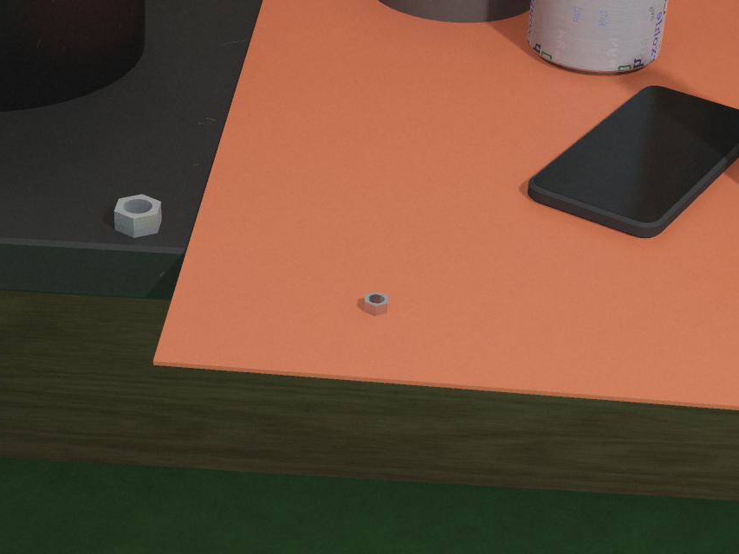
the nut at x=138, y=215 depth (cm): 71.9
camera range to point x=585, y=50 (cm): 87.3
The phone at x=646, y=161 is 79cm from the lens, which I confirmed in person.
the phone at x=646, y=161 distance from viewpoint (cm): 79
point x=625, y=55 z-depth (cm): 88
